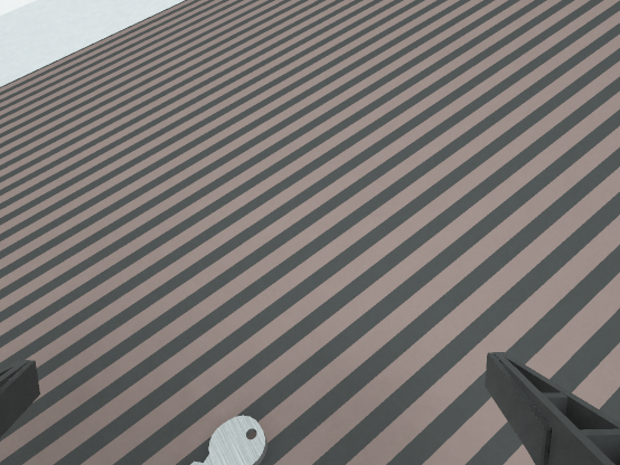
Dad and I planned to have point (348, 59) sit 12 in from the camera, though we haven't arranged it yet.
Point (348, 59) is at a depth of 15 in.
